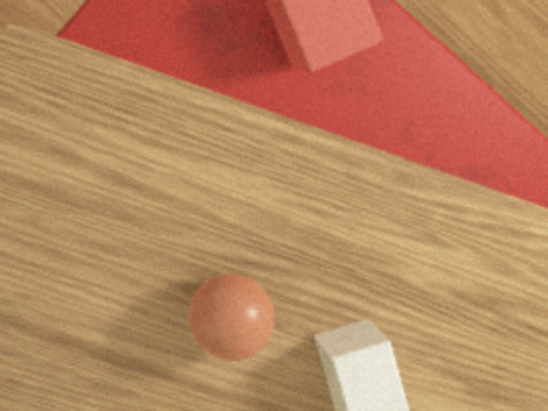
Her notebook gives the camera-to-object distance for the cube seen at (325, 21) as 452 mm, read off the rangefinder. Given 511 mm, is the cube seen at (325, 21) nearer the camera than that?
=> yes
